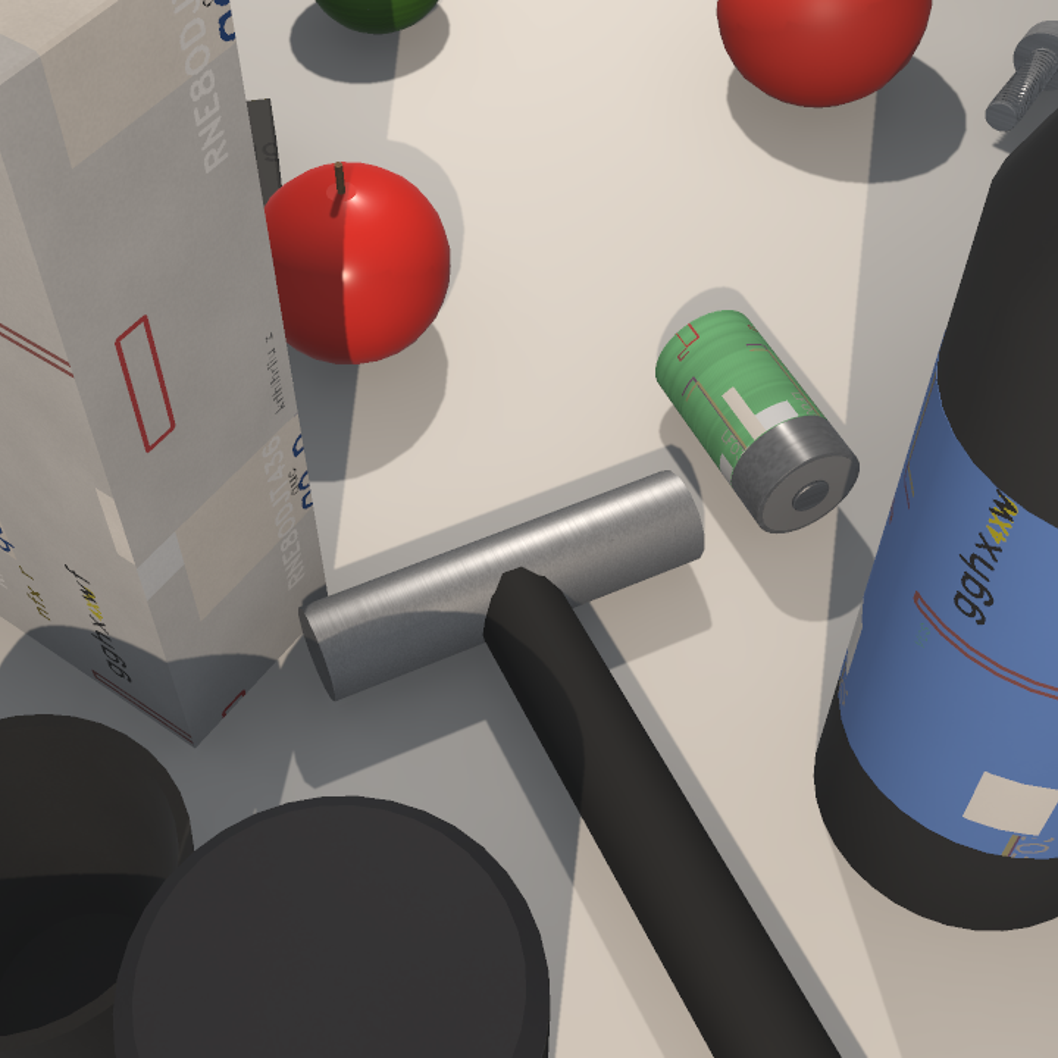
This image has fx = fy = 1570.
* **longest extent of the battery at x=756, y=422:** 7 cm
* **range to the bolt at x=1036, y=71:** 55 cm
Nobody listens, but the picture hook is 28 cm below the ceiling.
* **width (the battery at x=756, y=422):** 3 cm
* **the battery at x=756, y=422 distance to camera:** 44 cm
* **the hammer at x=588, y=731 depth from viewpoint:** 39 cm
